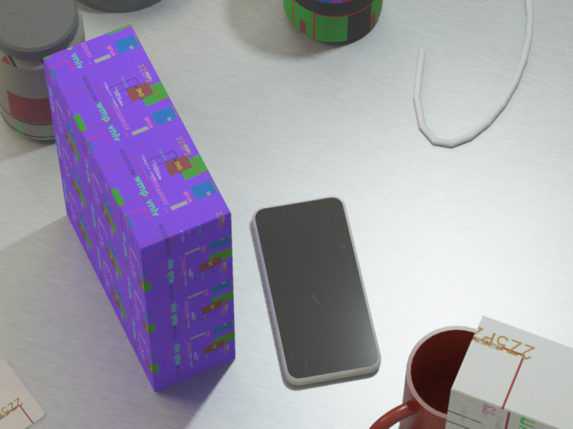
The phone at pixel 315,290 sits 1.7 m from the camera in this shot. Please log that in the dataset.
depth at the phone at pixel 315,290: 1.7 m.
